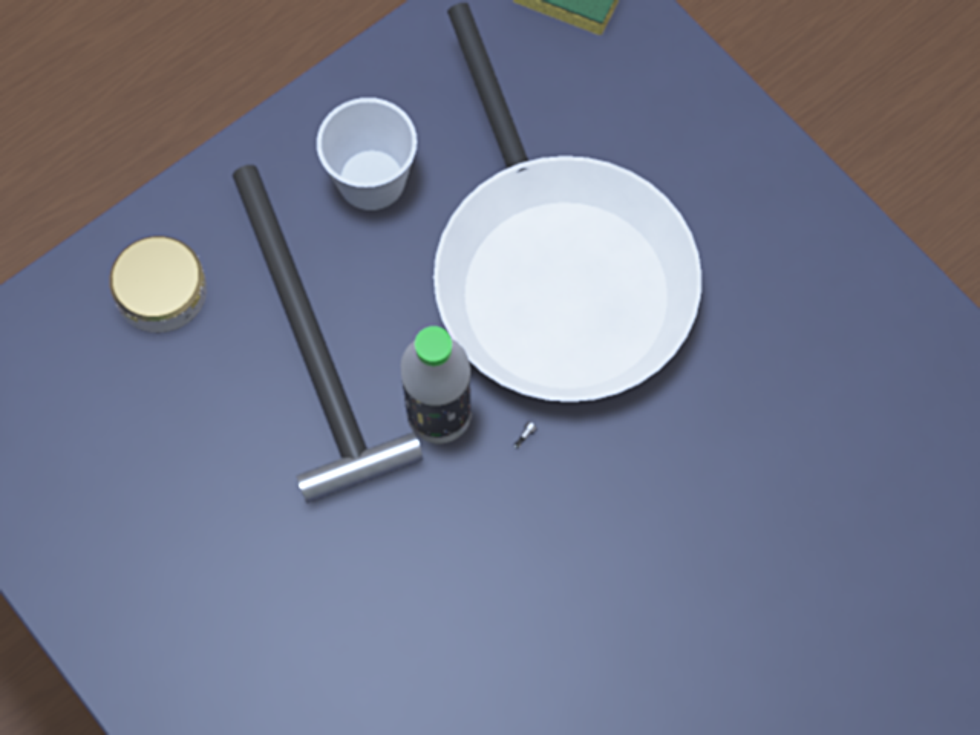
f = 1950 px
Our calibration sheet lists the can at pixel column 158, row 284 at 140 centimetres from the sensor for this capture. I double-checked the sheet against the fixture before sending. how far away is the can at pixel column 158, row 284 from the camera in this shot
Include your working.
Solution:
Depth = 140.0 cm (given)
So the depth is 140.0 cm.
